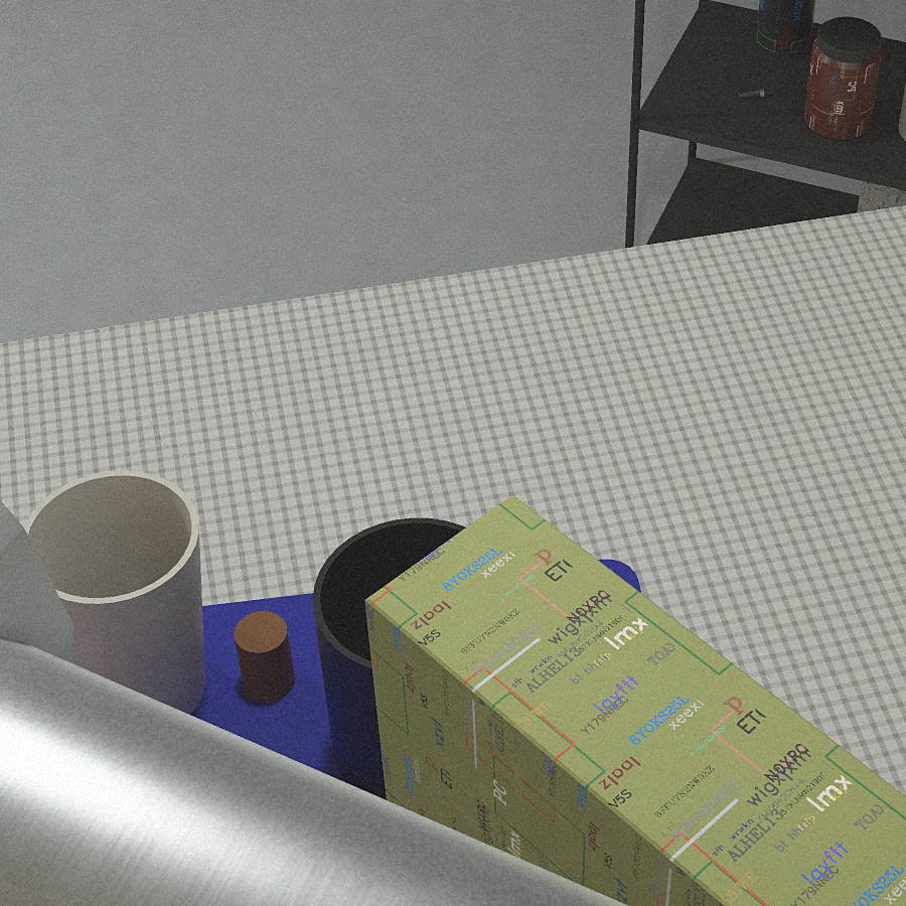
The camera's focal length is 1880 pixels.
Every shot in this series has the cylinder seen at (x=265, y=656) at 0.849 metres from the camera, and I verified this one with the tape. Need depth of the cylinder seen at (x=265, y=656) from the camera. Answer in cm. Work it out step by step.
Depth ≈ 84.9 cm (as stated)
No estimate is needed, so the answer is 84.9 cm.
